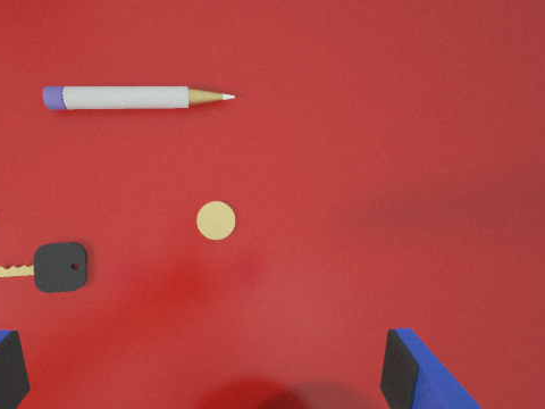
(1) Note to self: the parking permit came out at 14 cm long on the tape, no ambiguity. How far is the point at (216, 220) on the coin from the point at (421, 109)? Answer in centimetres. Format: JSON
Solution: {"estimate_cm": 15.9}
